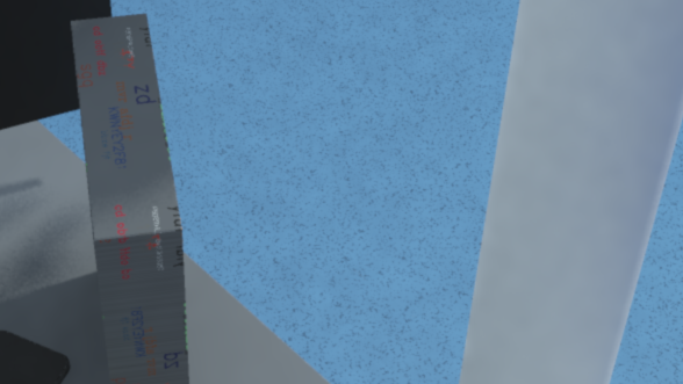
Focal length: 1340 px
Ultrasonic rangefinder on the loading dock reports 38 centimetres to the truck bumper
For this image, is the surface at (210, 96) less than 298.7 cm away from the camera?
Yes
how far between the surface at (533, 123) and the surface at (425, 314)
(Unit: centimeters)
About 160.7 cm
